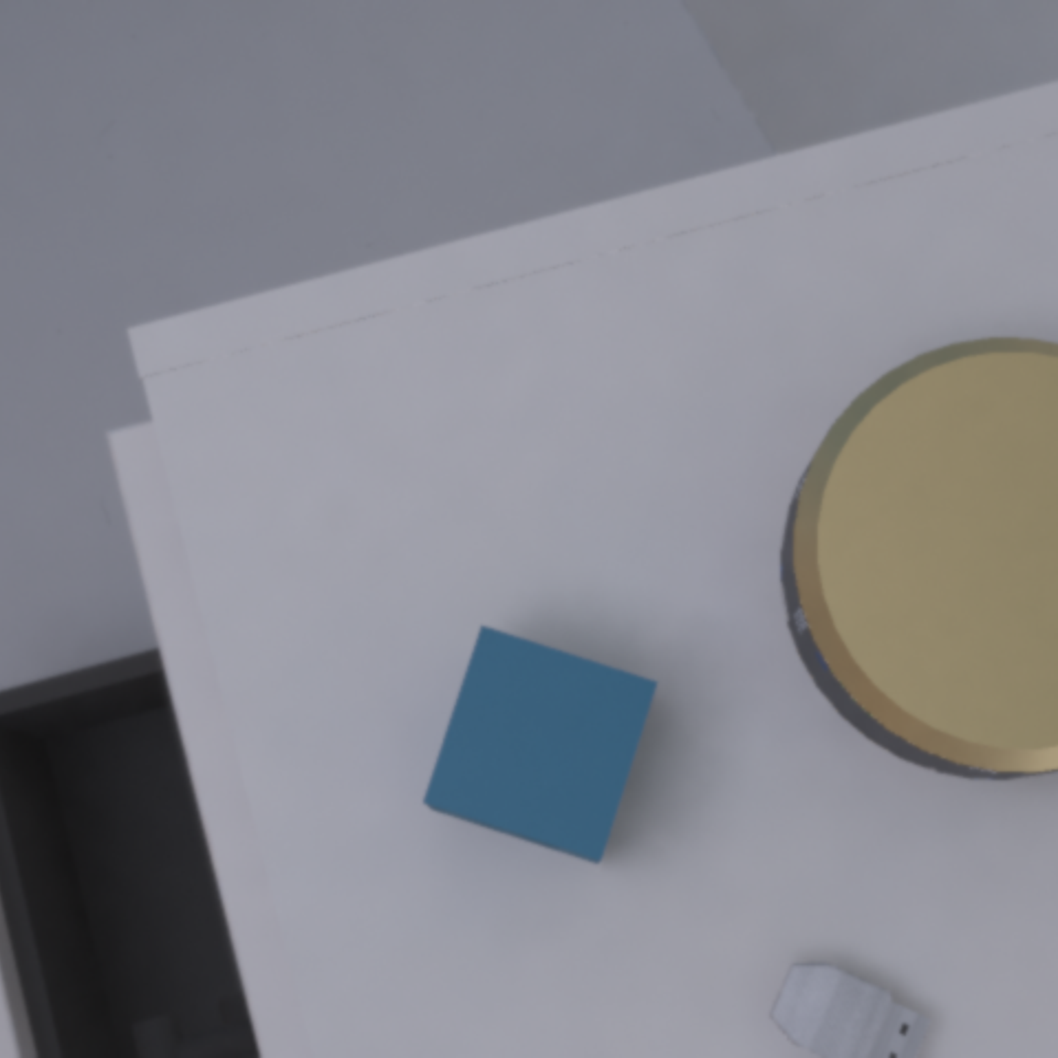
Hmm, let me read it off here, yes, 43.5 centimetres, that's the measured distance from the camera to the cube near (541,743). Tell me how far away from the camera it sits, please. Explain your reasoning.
Distance: about 43.5 cm, as given
So the depth is 43.5 cm.
